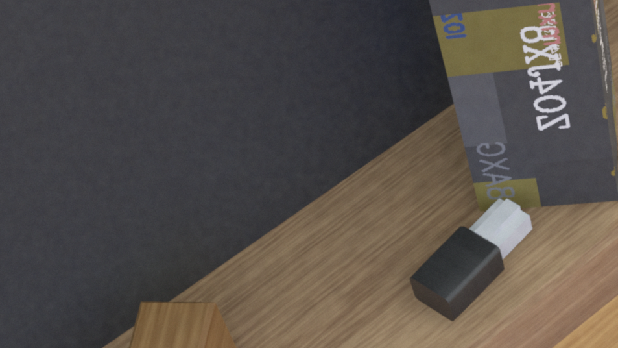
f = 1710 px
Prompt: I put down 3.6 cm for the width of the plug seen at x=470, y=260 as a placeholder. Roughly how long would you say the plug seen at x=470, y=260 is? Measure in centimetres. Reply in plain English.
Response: The true length of the plug seen at x=470, y=260, not its pixel size, is 4 cm.

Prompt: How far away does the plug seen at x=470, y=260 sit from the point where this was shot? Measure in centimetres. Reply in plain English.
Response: The plug seen at x=470, y=260 is at a depth of 49.5 cm.

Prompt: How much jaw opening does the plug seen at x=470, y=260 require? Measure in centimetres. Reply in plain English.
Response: The width across the plug seen at x=470, y=260 works out to 1.8 cm.

